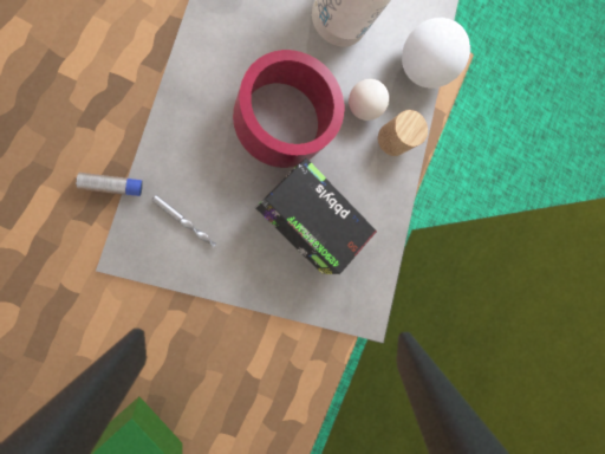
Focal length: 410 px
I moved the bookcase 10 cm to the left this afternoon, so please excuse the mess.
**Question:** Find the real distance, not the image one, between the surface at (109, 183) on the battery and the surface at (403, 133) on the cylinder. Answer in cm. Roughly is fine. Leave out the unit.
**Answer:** 27

